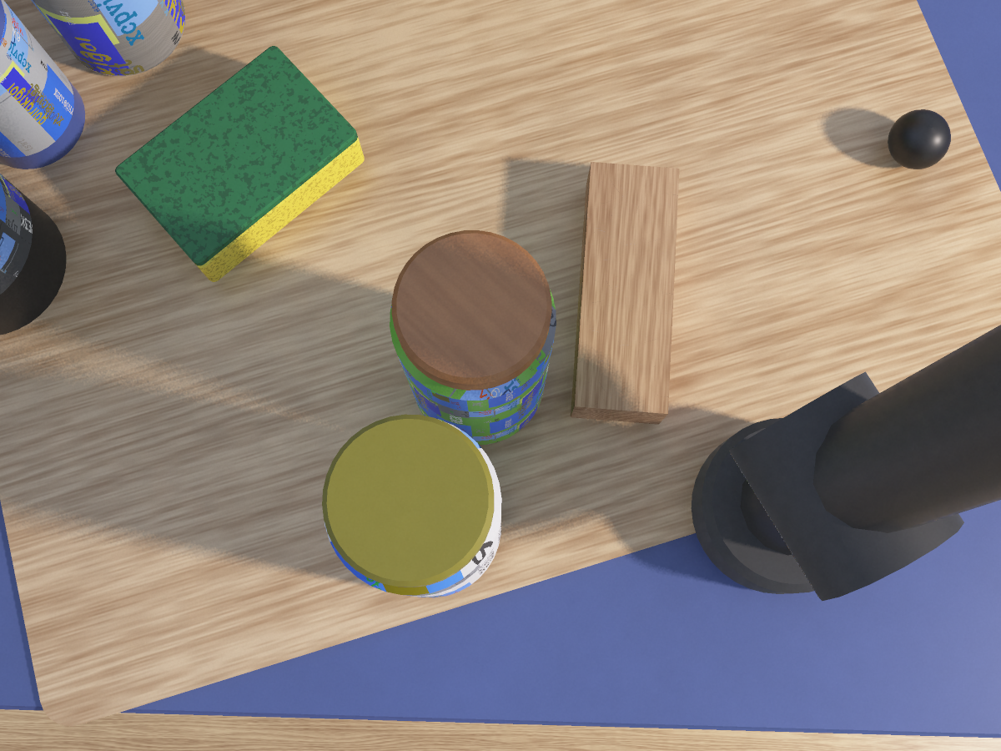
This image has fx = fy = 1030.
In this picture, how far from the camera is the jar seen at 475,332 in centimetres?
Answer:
roughly 38.2 cm
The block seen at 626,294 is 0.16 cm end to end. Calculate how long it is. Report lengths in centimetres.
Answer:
0.16 cm can't be right. It looks like about 12.8 cm.
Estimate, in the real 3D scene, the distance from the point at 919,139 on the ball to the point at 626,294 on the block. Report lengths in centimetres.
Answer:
roughly 17.1 cm
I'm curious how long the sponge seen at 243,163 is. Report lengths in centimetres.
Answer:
roughly 10.3 cm
